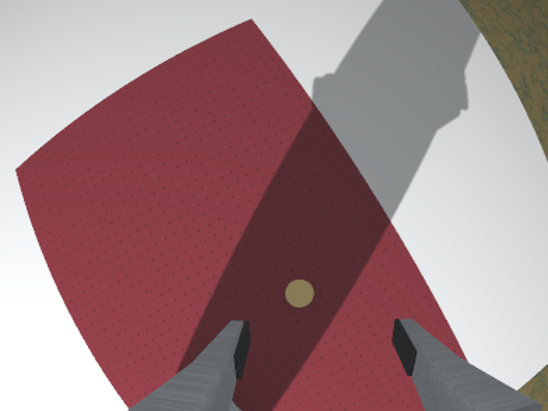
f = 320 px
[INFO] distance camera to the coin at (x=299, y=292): 0.269 m.
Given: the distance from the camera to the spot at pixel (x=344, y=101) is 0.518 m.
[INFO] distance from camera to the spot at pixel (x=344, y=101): 0.518 m.
